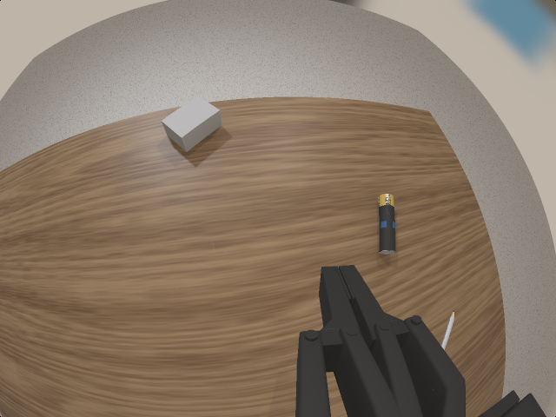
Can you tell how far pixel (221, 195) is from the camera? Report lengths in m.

~0.21 metres.

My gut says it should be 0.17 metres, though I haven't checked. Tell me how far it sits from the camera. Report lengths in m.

~0.21 metres.

